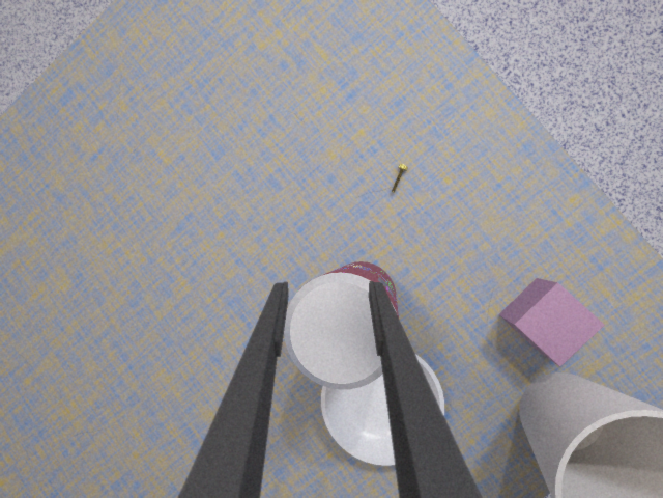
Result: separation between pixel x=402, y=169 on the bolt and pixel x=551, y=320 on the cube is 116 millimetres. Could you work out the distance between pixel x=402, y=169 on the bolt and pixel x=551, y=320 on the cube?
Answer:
116 millimetres
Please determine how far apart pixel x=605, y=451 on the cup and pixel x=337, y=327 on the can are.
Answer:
185 millimetres
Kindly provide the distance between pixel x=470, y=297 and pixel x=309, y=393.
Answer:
118 millimetres
